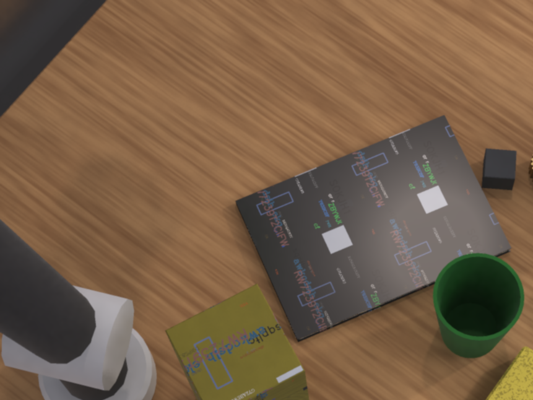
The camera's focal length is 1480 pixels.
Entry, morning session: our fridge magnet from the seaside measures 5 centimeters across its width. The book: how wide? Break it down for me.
Distance ≈ 124.0 cm
Endpoints: (343, 156), (404, 297)
Size in the image = sqrt((404 - 343)^2 + (297 - 156)^2) = 154 px
Real size = distance * size in the image / focal length = 124.0 * 154 / 1480 = 12.9 cm
